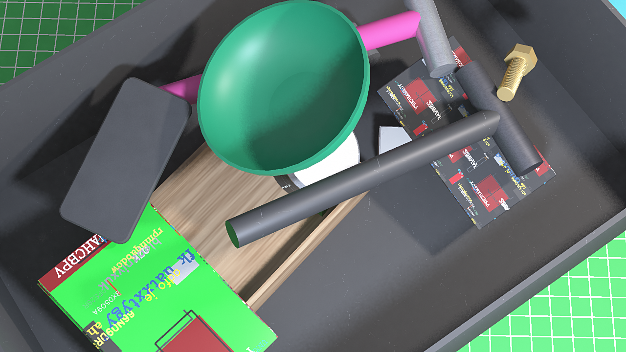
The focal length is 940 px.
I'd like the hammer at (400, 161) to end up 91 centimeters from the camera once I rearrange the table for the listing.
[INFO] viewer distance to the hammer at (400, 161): 79.8 centimeters
